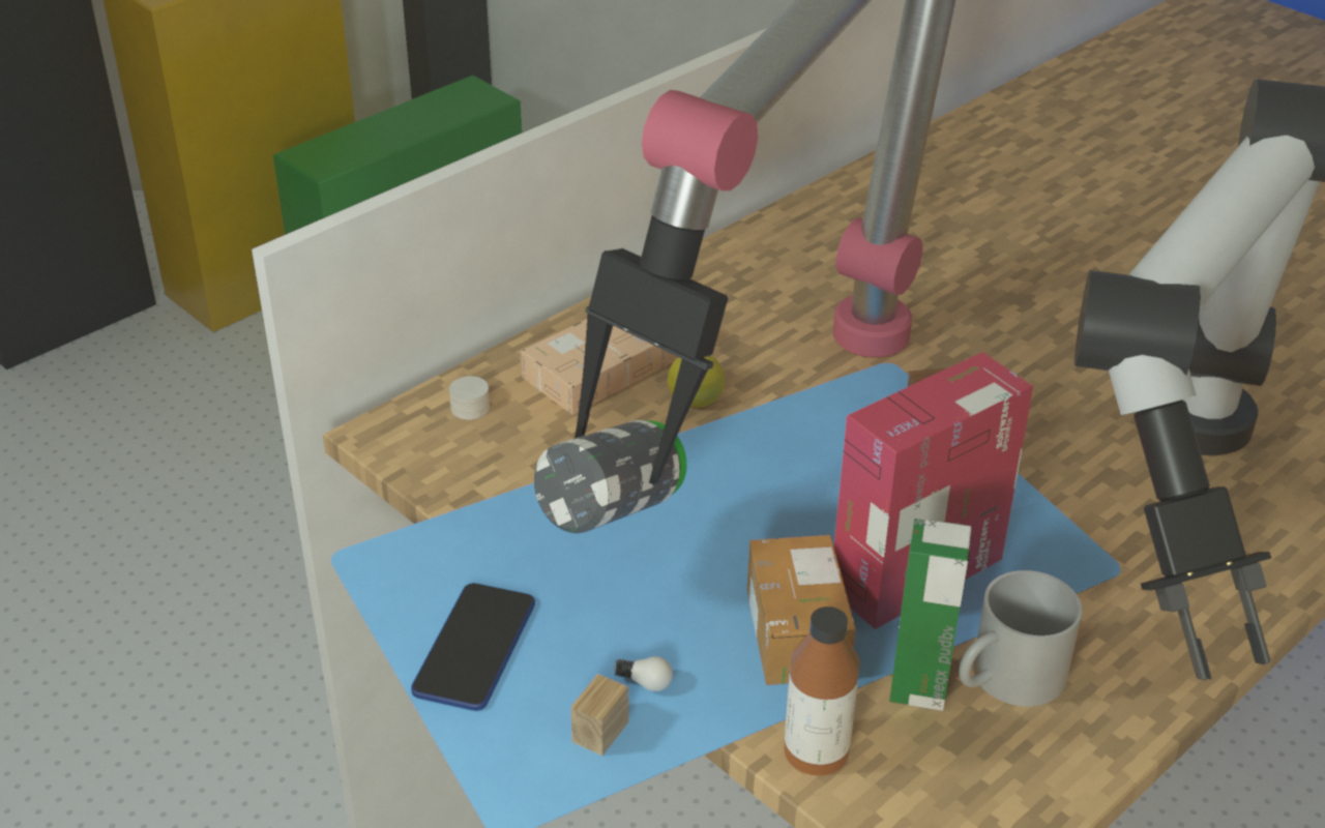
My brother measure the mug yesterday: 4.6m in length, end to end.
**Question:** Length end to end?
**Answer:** That 4.6m doesn't fit this picture. I'd estimate 0.12m.

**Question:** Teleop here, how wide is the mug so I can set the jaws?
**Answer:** about 0.08m

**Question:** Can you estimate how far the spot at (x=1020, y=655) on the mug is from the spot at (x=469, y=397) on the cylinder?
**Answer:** about 0.66m

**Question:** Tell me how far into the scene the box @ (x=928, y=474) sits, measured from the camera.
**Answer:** about 1.48m

